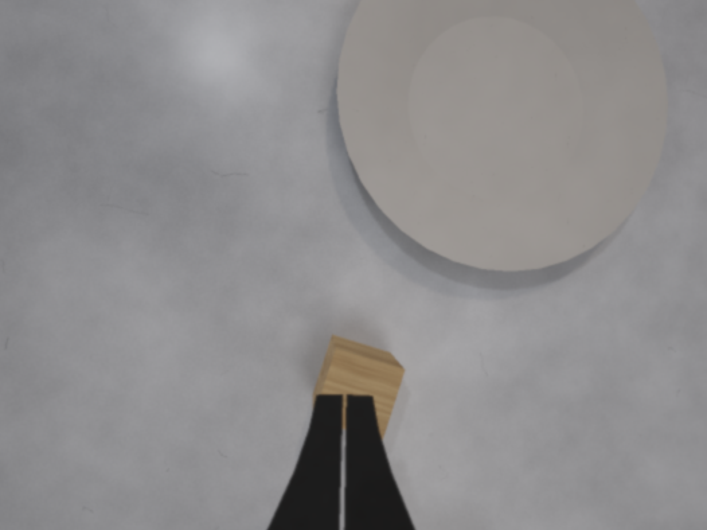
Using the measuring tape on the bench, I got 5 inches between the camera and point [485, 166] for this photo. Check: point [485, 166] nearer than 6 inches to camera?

yes

